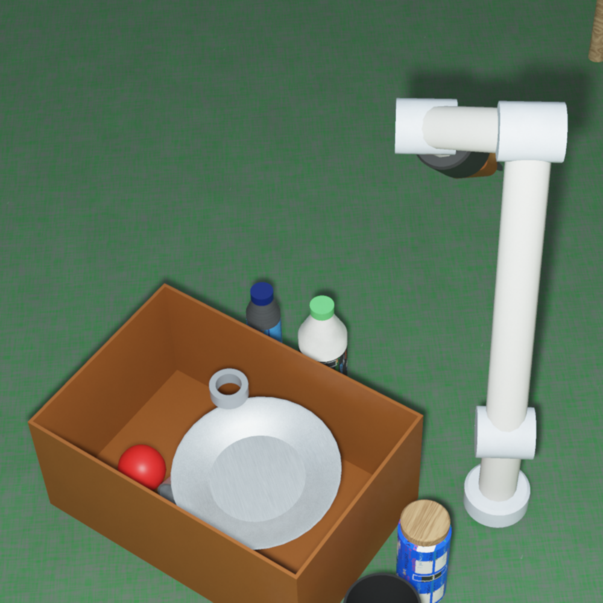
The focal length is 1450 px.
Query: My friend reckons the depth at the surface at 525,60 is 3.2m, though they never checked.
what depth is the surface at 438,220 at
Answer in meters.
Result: 2.13 m
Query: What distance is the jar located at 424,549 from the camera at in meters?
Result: 1.61 m
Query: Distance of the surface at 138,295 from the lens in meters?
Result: 2.05 m
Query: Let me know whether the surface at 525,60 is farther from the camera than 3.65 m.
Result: Nope
